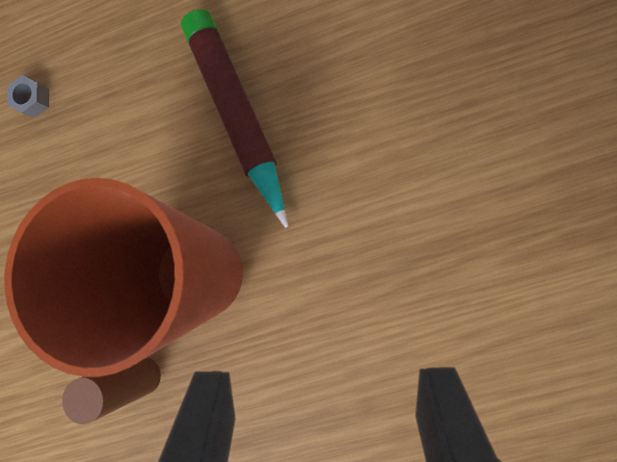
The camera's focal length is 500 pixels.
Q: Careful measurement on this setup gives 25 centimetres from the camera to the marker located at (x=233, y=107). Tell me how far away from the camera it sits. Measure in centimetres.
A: 25 centimetres
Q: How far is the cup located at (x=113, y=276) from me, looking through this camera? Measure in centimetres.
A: 23 centimetres
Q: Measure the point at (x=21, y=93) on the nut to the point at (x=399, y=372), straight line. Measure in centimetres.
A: 26.4 centimetres
